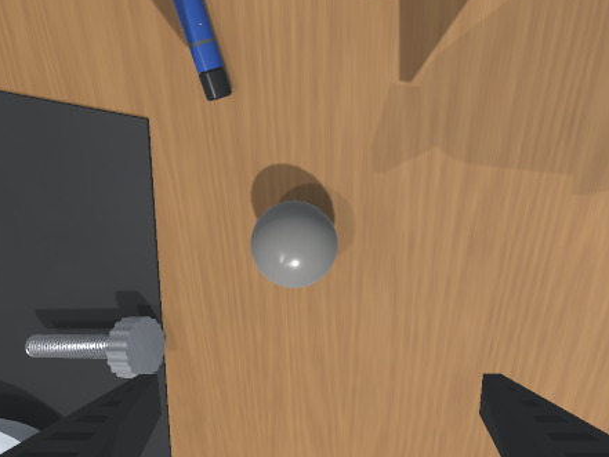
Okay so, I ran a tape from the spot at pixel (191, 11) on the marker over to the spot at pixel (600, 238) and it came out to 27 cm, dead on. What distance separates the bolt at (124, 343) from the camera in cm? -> 37.1
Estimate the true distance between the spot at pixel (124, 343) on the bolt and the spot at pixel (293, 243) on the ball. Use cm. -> 17.7
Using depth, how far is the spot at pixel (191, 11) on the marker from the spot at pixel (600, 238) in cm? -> 27
